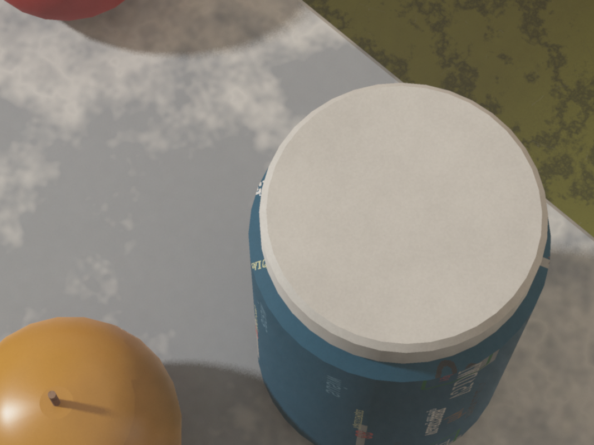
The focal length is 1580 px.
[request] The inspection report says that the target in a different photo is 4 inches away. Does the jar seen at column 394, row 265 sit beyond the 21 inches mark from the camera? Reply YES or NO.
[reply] NO
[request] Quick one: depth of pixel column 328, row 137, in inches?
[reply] 18
